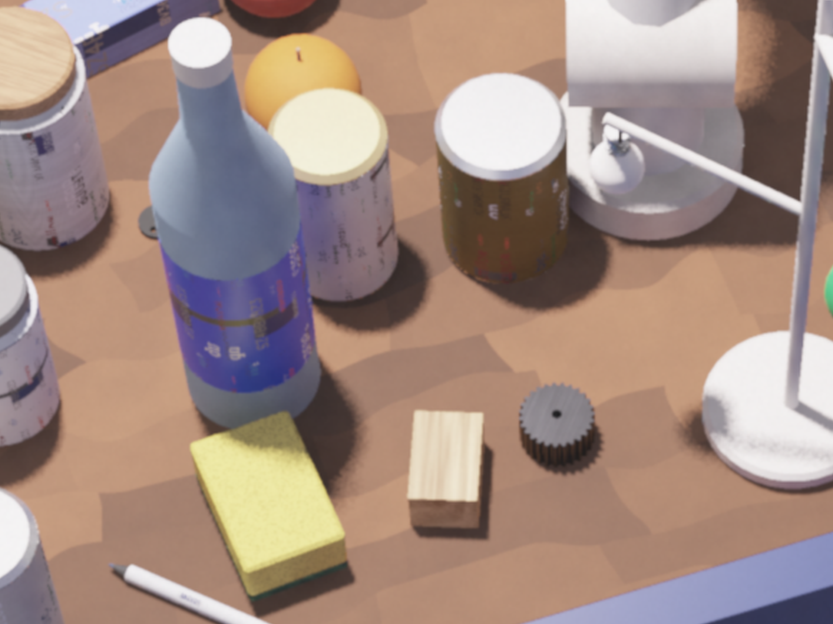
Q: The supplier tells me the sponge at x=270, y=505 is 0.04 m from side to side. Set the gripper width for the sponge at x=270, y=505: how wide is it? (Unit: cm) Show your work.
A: Actual size ≈ 4.0 cm (from the question)
So the width is 4.0 cm.
